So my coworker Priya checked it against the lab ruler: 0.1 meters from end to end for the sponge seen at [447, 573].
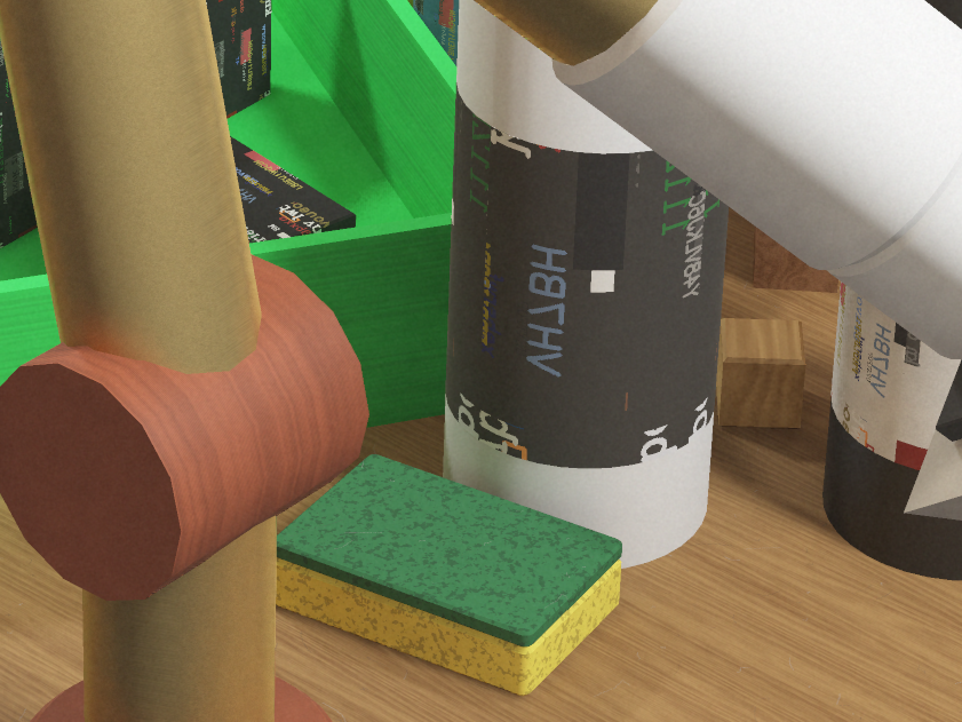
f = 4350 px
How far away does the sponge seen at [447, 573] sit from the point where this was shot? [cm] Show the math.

Physical size = 10.0 cm (given)
Edge pixels: (294, 520), (596, 627)
Apparent size = √((596 − 294)² + (627 − 520)²) = 320 px
Distance from the camera = focal length × physical size / apparent size = 4350 × 10.0 / 320 = 135.9 cm
